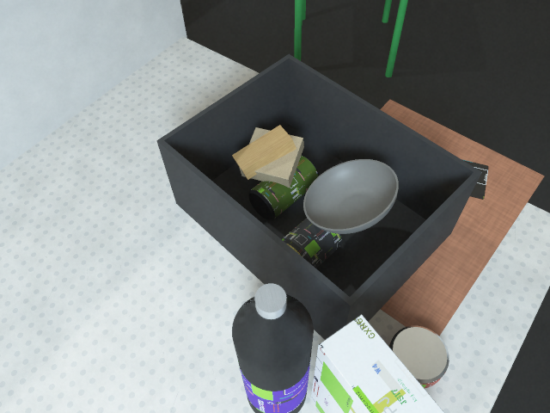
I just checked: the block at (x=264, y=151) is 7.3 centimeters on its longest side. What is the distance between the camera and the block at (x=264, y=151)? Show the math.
True size ≈ 7.3 cm (given)
Edges: (239, 167), (288, 136)
Size in the image = √((288 - 239)² + (167 - 136)²) = 58 px
Focal length ≈ 490 px
Distance from the camera = focal length · true size / size in the image = 490 · 7.3 / 58 = 61.7 cm
